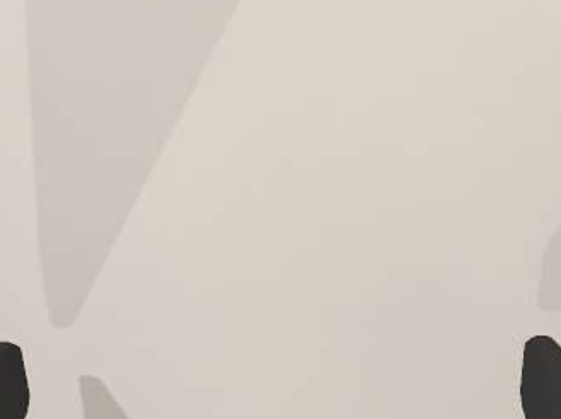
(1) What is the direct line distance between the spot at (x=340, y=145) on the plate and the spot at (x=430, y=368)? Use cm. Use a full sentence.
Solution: The distance from the spot at (x=340, y=145) on the plate to the spot at (x=430, y=368) is 4.6 centimetres.
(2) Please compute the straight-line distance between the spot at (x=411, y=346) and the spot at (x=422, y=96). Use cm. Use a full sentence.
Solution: Measured in 3D, the distance from the spot at (x=411, y=346) to the spot at (x=422, y=96) is 4.6 centimetres.
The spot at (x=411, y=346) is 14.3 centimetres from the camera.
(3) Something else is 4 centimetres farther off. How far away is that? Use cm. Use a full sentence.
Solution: It works out to 18.3 centimetres.
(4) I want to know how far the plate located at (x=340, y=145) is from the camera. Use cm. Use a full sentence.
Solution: Relative to the camera, the plate located at (x=340, y=145) sits at a depth of 12.7 centimetres.
